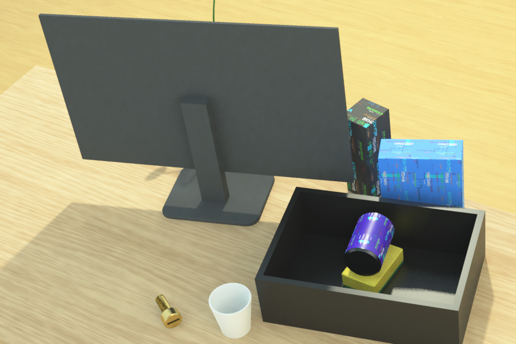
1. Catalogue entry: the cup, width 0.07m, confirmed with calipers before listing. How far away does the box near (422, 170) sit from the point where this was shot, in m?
2.1m
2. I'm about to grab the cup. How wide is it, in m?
0.07m
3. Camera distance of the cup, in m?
2.08m
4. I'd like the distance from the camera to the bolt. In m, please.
2.07m
